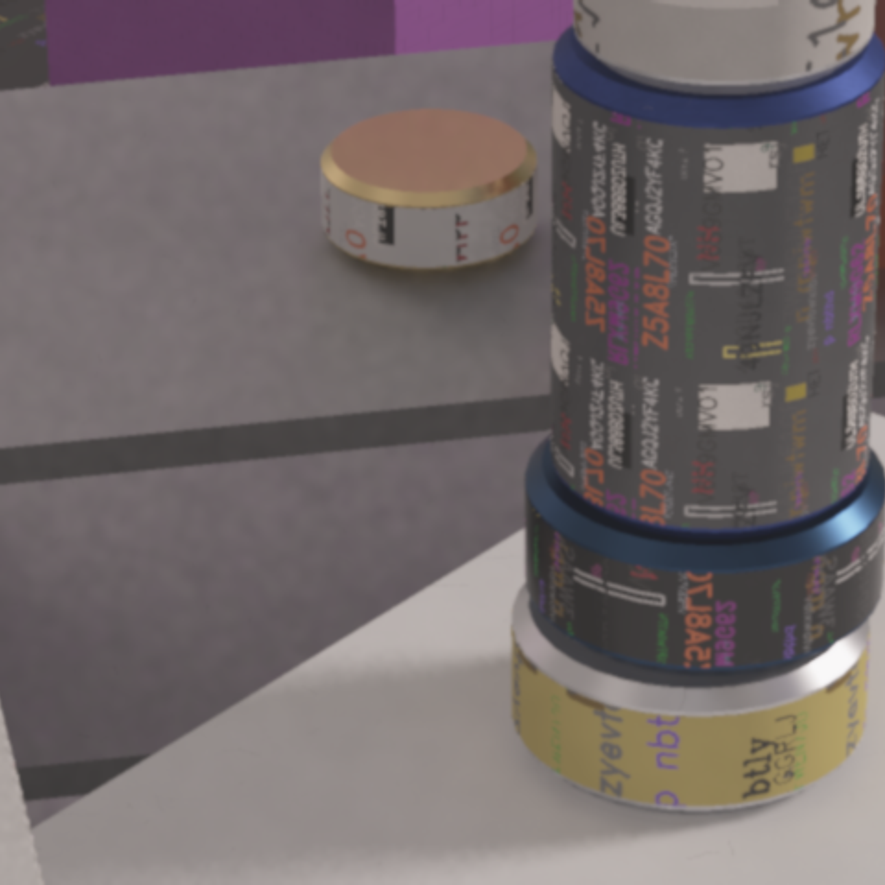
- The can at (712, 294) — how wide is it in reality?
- 7.2 centimetres.
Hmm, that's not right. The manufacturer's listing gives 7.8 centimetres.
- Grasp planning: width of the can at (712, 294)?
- 7.8 centimetres.
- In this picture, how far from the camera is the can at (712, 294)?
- 104.5 centimetres.
